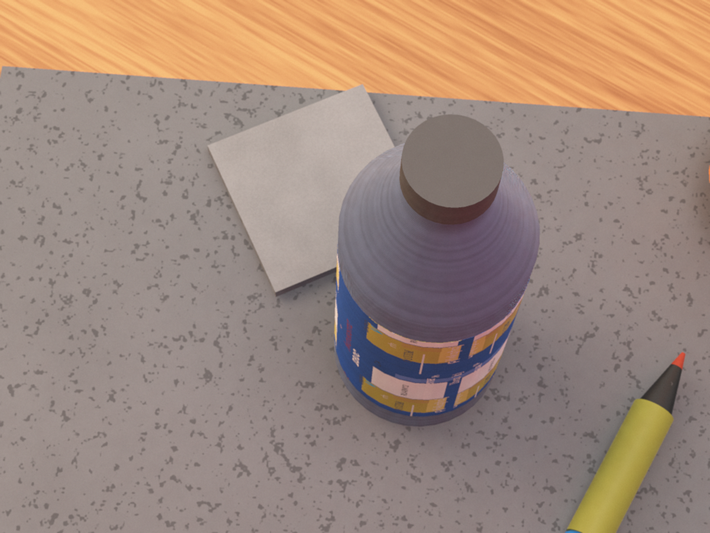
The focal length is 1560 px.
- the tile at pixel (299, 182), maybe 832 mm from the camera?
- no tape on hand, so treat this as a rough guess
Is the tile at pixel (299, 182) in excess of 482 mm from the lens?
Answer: Yes
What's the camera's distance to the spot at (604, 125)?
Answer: 658 mm
